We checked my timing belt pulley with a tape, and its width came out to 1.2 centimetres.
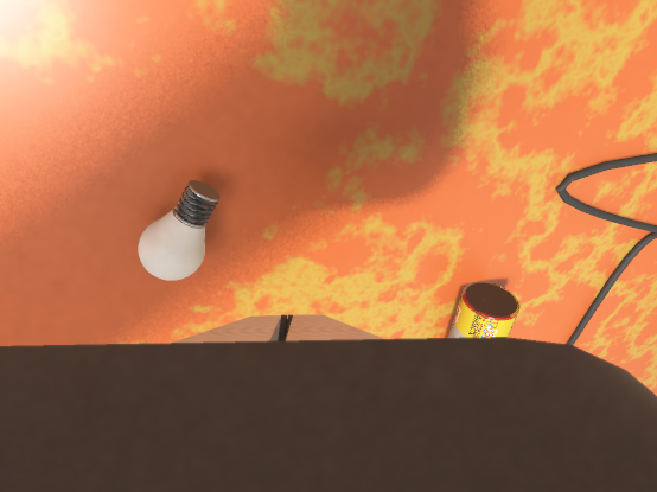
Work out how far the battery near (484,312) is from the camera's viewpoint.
Close to 24 centimetres.
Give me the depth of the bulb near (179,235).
Around 15.3 centimetres.
